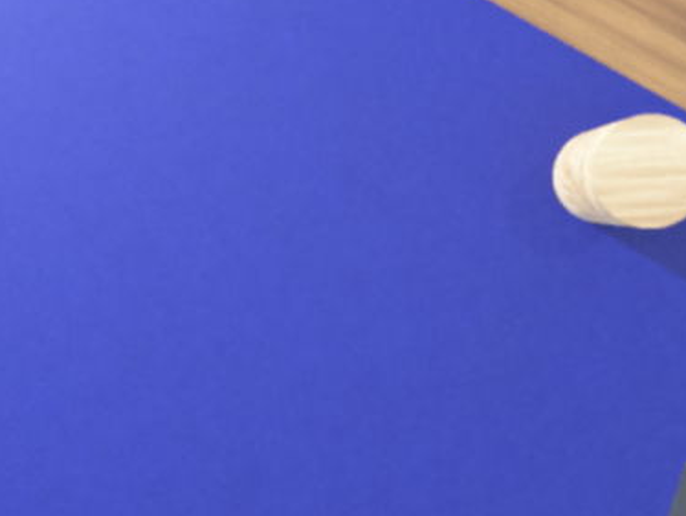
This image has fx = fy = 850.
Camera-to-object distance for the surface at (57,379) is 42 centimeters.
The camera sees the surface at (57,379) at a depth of 42 centimeters.
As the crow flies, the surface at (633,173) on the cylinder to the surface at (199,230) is 19.9 centimeters.
